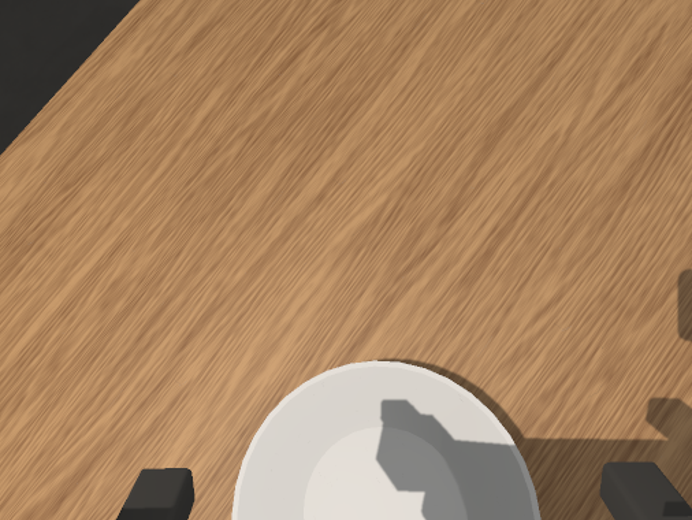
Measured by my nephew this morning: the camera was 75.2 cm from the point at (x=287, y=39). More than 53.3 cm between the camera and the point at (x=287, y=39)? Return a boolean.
true
